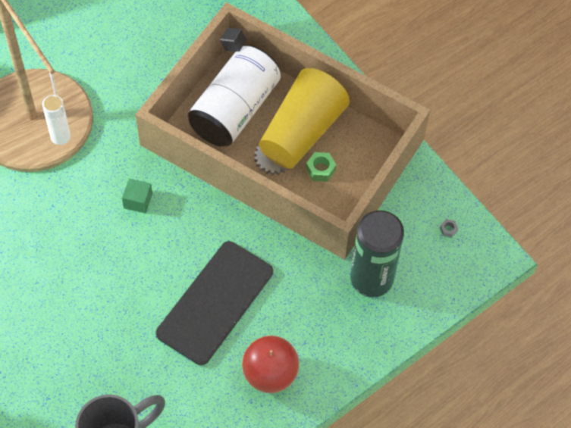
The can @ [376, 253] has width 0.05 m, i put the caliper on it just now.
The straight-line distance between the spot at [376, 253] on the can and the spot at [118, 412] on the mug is 0.33 m.
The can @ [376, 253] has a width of 0.05 m.
